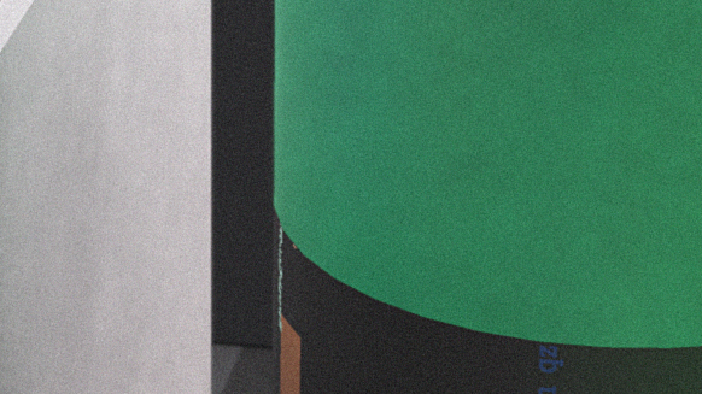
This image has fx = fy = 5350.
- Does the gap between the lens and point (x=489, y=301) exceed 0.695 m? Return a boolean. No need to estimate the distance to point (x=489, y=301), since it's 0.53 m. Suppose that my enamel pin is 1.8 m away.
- False.
